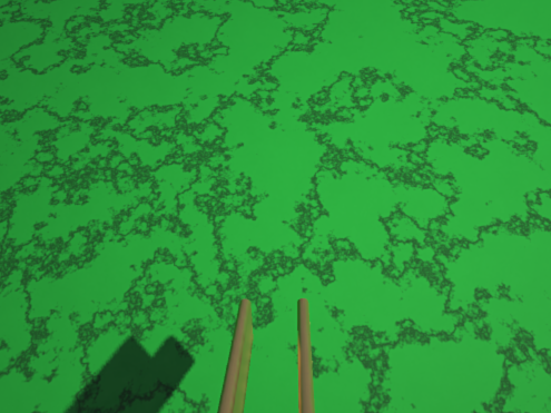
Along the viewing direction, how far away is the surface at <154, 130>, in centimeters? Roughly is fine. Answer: approx. 36cm
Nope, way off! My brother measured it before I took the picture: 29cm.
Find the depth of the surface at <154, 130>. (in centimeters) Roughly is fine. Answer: 29cm
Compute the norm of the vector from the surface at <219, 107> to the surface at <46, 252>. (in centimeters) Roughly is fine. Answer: approx. 15cm
